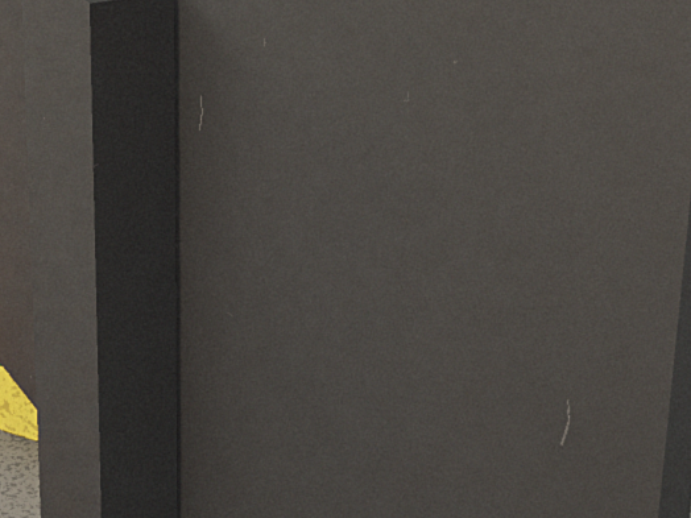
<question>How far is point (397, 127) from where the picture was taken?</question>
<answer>About 53.9 cm</answer>
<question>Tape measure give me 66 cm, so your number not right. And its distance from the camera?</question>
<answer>66 cm</answer>
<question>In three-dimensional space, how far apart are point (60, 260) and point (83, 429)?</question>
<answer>About 6.4 cm</answer>
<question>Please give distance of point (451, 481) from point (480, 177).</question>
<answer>About 9.8 cm</answer>
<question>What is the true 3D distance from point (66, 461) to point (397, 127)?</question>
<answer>About 28.2 cm</answer>
